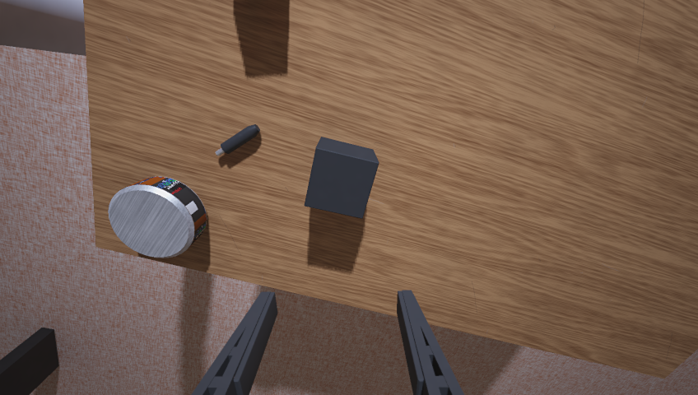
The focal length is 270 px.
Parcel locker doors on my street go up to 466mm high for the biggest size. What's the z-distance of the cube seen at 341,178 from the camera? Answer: It's about 233mm away.
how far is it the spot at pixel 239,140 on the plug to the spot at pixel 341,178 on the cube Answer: My estimate is 113mm.
